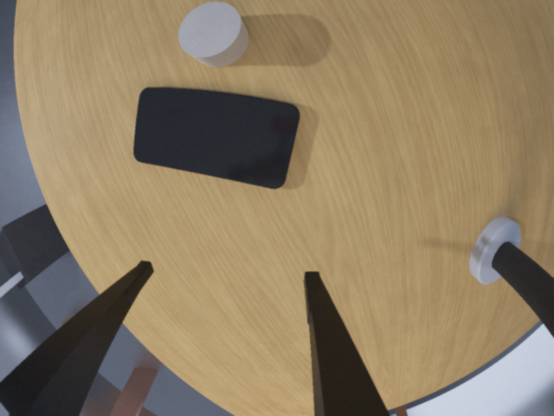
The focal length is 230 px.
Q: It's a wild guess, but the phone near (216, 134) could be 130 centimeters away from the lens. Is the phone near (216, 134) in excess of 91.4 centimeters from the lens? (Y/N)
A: N.
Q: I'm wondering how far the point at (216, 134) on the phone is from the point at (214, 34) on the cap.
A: 7.8 centimeters.
